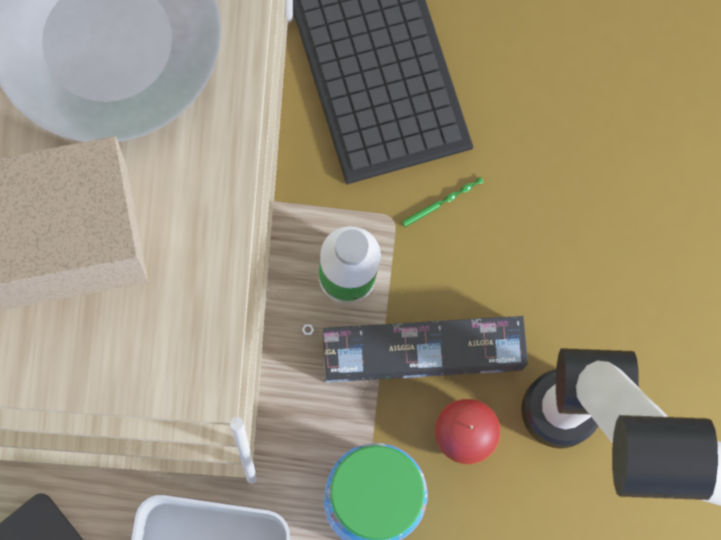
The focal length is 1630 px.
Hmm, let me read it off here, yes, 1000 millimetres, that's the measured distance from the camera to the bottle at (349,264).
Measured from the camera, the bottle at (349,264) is 1000 millimetres away.
